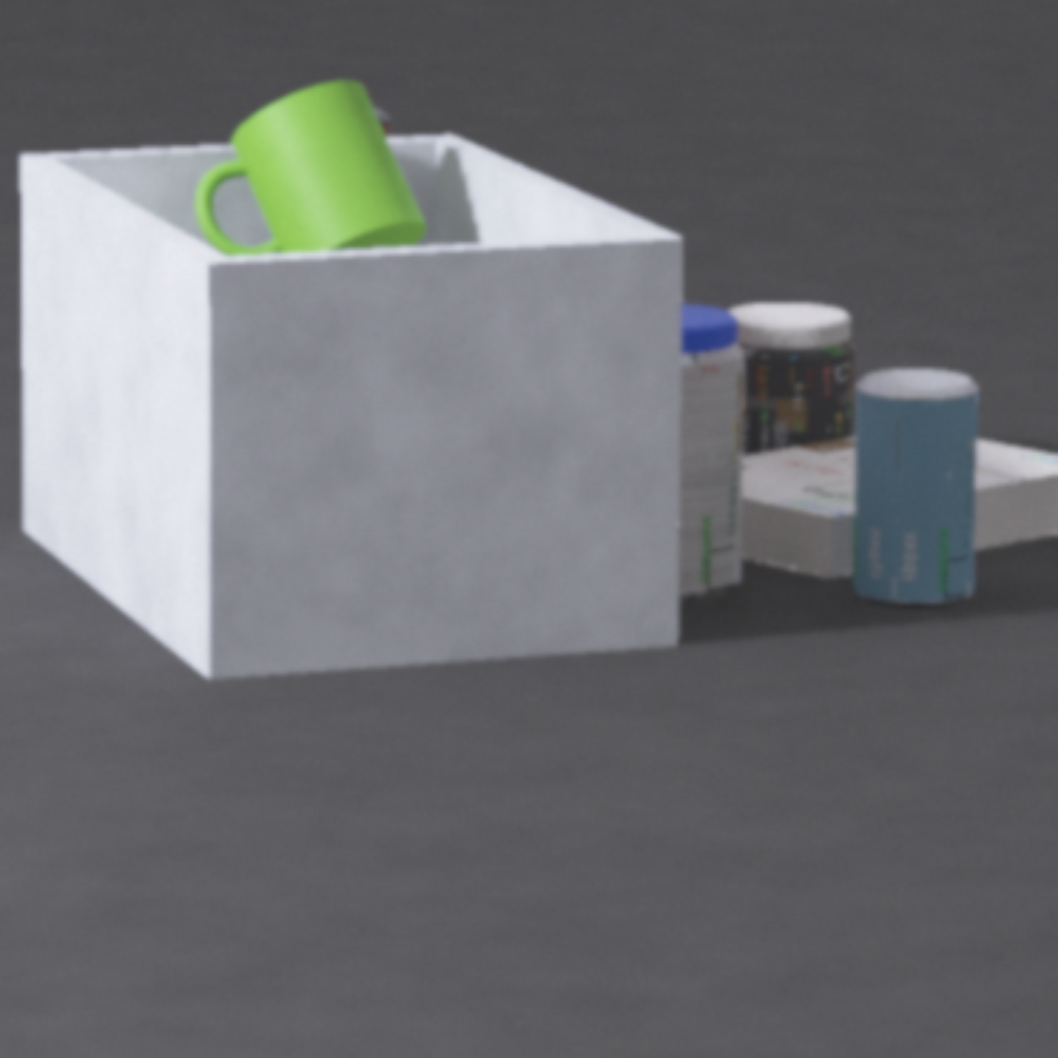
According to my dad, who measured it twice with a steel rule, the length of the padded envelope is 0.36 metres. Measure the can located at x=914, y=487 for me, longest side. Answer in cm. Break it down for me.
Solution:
Depth ~ 331.6 cm
Endpoints: (912, 607), (917, 371)
Size in pixels = sqrt((917 - 912)**2 + (607 - 371)**2) = 236 px
Focal length ~ 6080 px
Physical size = depth * size in pixels / focal length = 331.6 * 236 / 6080 = 12.9 cm
